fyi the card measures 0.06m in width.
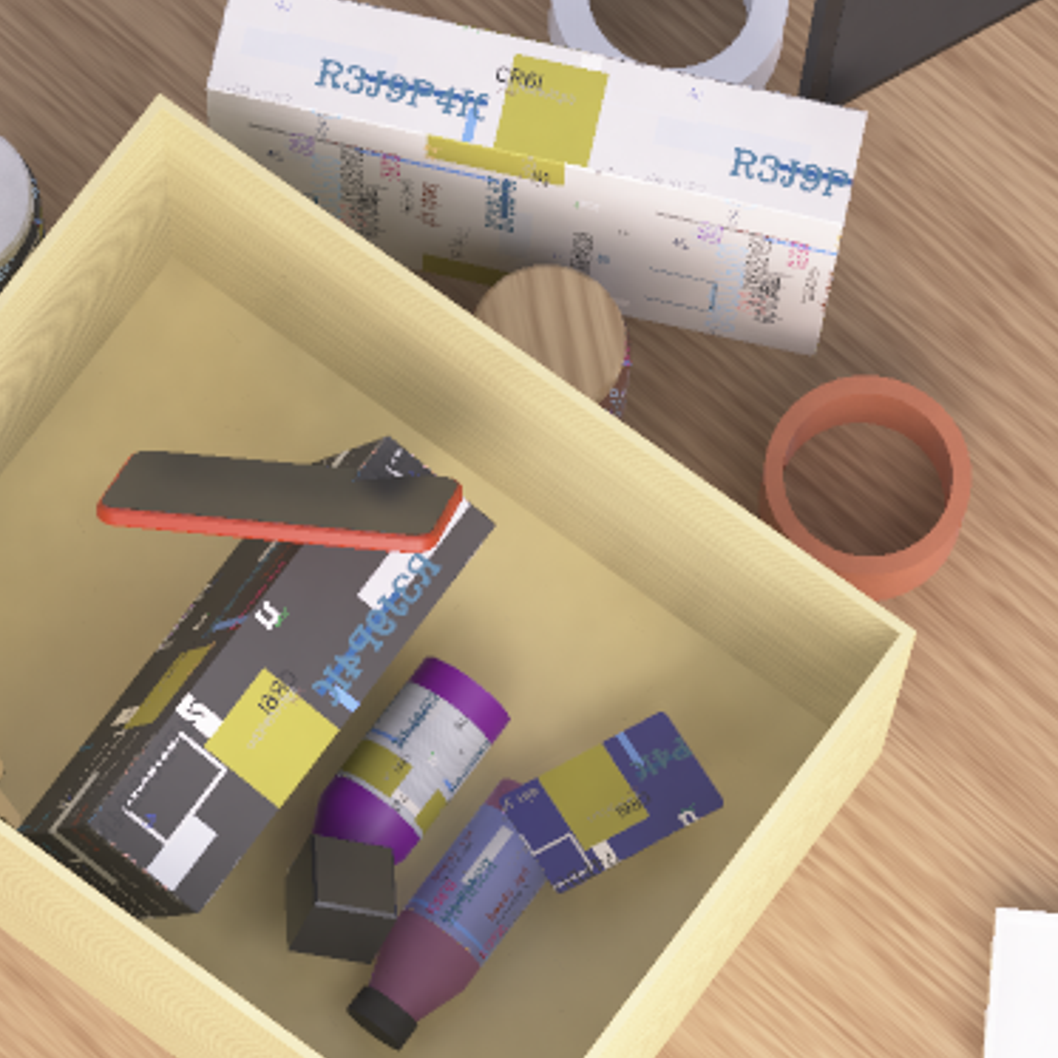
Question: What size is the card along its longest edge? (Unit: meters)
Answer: 0.1m

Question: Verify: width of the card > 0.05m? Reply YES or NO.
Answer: YES

